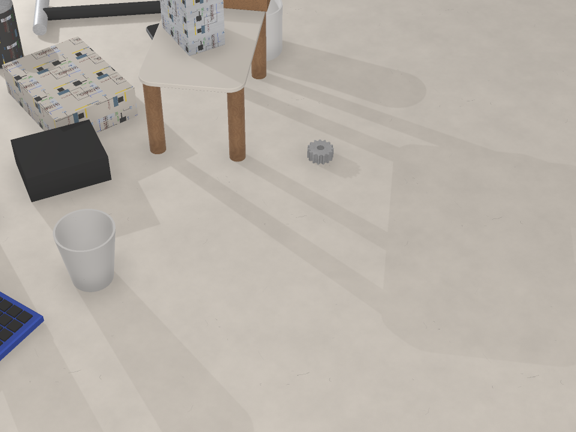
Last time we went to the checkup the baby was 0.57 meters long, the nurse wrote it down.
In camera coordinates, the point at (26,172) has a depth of 1.49 meters.
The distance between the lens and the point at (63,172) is 1.5 meters.
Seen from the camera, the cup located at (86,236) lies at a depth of 1.39 meters.
